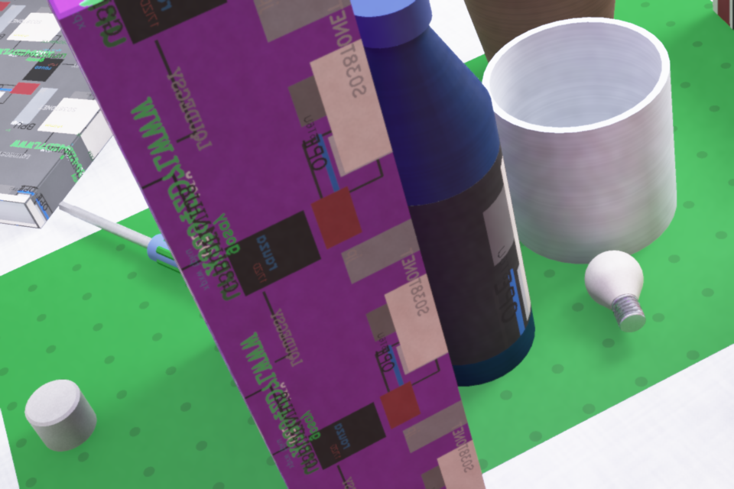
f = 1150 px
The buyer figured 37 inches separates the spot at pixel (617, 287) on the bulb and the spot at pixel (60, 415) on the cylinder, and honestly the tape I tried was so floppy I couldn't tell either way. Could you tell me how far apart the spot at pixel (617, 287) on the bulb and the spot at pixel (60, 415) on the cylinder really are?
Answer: 9.8 inches
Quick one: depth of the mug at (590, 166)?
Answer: 19.2 inches
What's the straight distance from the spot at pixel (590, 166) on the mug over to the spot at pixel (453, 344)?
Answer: 3.8 inches
